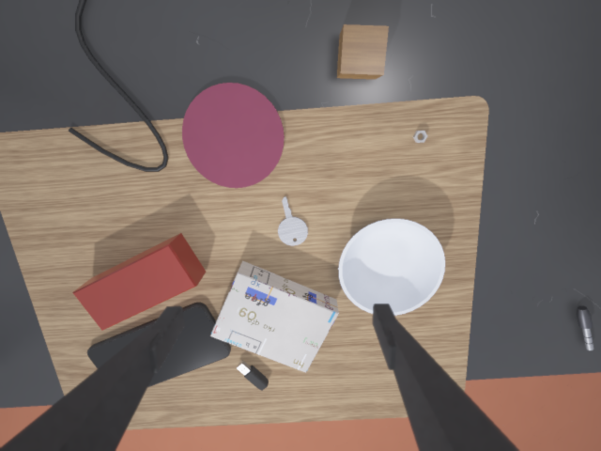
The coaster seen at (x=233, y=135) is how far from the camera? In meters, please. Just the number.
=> 0.295
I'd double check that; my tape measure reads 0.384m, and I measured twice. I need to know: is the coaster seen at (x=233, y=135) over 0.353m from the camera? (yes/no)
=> yes
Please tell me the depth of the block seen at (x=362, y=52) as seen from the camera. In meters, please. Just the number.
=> 0.324
